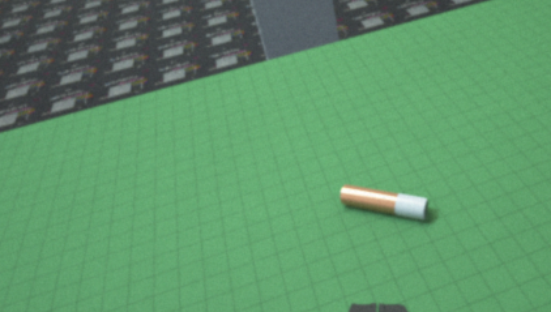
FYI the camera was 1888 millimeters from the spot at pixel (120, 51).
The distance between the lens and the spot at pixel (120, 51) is 1888 millimeters.
